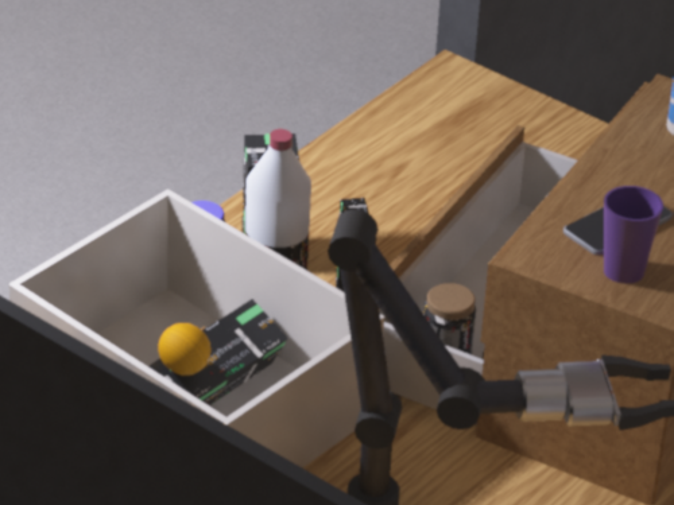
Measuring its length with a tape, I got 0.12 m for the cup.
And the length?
0.12 m
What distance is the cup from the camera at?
3.22 m
